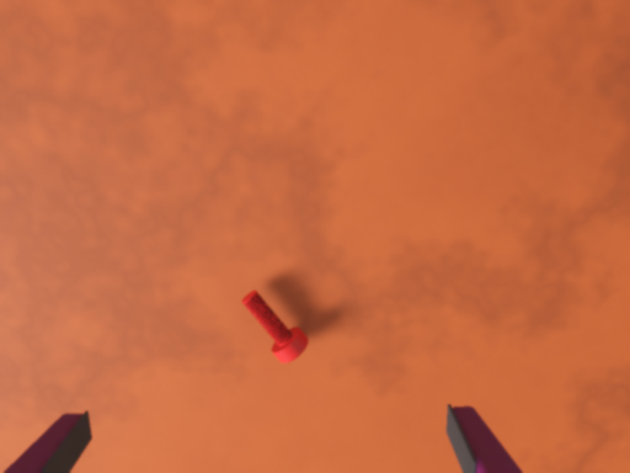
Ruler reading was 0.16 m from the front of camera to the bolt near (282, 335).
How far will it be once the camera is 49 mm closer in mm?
111
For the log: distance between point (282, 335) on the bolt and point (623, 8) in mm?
136
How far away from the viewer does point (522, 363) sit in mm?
172
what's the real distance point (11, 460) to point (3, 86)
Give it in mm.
132
